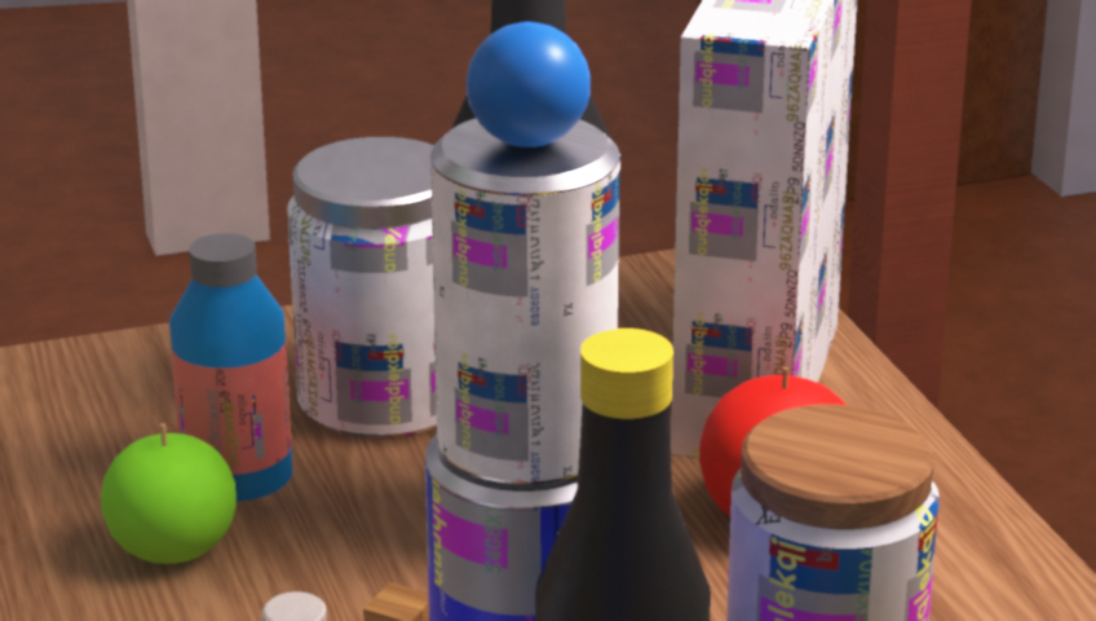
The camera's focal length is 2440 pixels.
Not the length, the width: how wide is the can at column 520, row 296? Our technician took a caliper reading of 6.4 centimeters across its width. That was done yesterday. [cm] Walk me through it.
True span ≈ 6.4 cm (as stated)
No estimate is needed, so the answer is 6.4 cm.
